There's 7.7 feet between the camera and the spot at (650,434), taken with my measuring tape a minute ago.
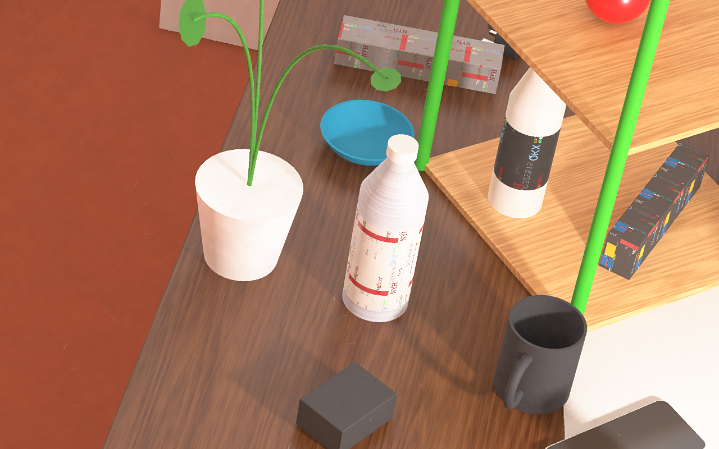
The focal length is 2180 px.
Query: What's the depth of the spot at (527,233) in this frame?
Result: Approx. 8.4 feet
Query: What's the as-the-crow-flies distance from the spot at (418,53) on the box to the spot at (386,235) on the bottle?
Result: Approx. 1.5 feet
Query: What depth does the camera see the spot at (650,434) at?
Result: 7.7 feet
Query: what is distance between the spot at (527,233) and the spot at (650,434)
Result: Approx. 1.1 feet
